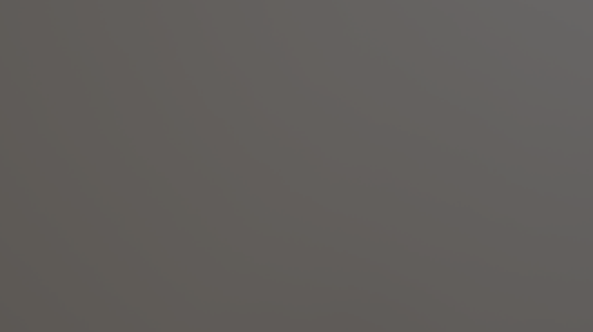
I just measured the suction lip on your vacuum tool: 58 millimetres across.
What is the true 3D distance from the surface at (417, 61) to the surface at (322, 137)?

about 32 millimetres

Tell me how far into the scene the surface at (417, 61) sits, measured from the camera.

about 162 millimetres

